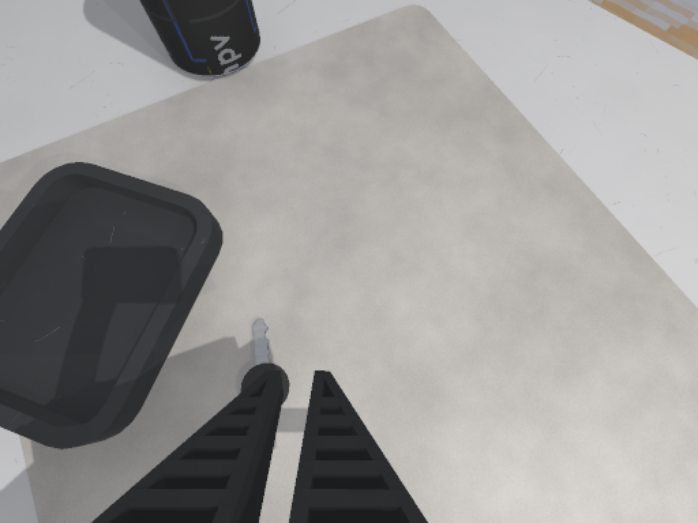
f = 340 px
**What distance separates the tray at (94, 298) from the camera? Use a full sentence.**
The distance from the camera to the tray at (94, 298) is 18.3 centimeters.

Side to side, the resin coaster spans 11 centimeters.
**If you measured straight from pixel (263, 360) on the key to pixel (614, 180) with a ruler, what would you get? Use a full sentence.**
The 3D distance between pixel (263, 360) on the key and pixel (614, 180) comes to 24.1 centimeters.

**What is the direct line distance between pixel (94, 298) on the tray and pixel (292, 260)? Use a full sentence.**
Going straight from pixel (94, 298) on the tray to pixel (292, 260) covers 10.7 centimeters.

